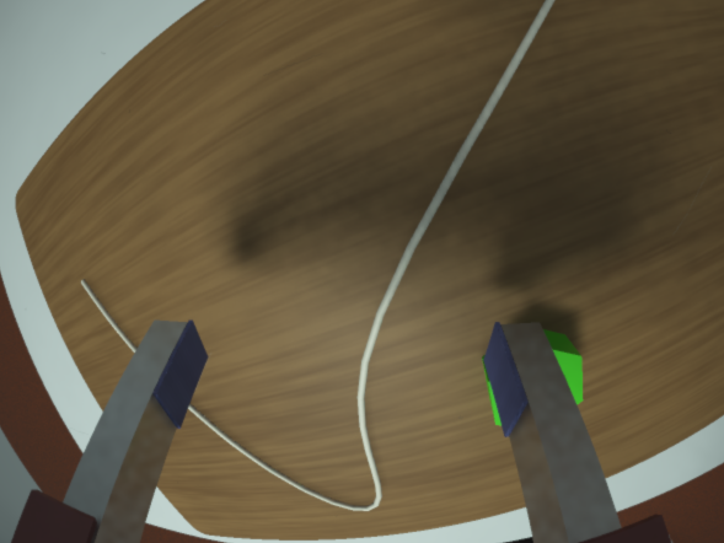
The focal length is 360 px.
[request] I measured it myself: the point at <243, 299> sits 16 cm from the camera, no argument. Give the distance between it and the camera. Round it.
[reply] The answer is 16 cm.
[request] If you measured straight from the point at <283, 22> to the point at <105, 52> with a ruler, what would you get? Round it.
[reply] It comes to 12 cm.
